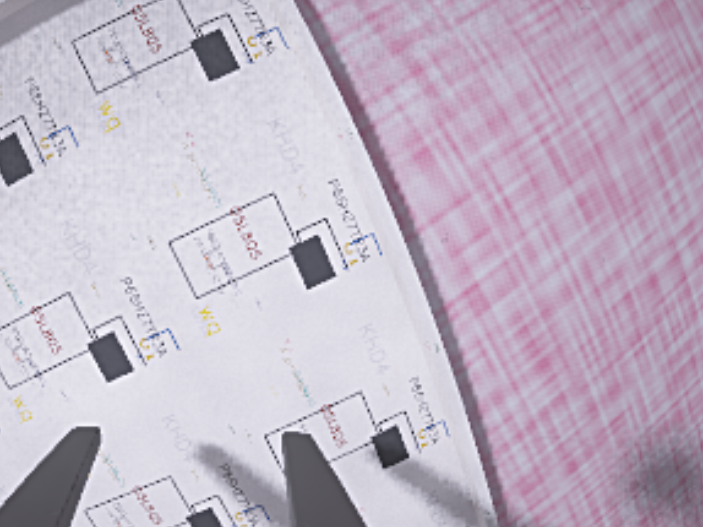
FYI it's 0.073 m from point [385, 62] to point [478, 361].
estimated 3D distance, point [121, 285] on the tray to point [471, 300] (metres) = 0.08
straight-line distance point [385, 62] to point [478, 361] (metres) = 0.073
